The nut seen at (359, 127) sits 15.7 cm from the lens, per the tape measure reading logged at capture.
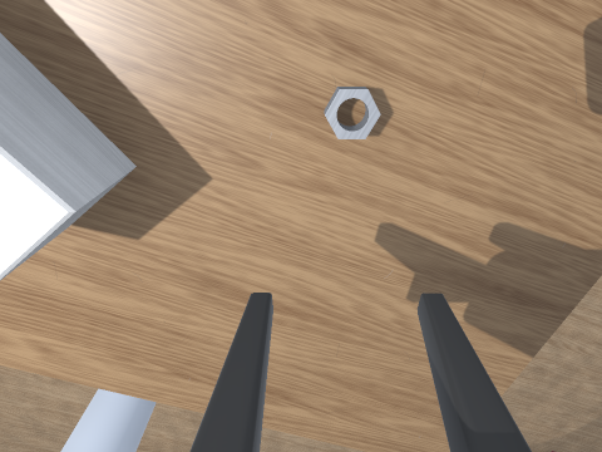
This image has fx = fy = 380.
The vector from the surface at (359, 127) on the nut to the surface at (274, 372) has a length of 14.9 cm.
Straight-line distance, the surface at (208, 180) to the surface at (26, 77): 7.5 cm.
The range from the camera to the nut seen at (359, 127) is 15.7 cm.
